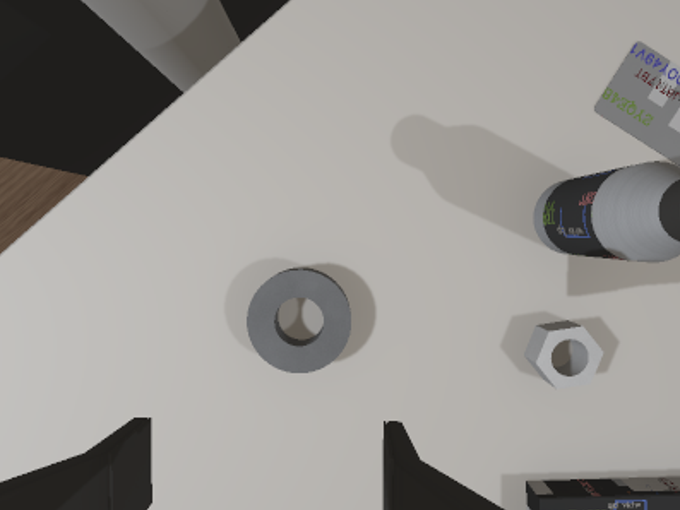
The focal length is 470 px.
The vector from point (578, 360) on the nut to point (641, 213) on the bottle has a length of 13.3 centimeters.
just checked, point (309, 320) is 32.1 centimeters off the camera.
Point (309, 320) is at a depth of 32.1 centimeters.
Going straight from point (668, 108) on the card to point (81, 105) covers 77.6 centimeters.
